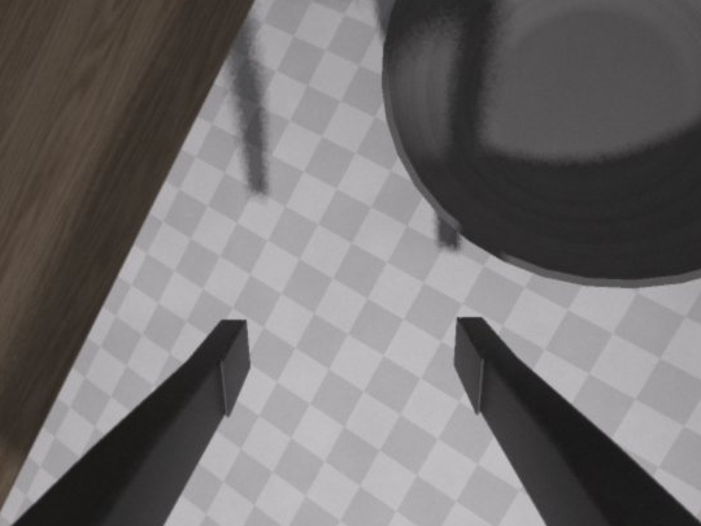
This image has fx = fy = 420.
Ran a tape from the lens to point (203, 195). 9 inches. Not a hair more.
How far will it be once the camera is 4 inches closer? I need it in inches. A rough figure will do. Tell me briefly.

It works out to 5 inches.

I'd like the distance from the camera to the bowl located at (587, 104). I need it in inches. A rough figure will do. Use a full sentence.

The camera depth at the bowl located at (587, 104) is 7 inches.

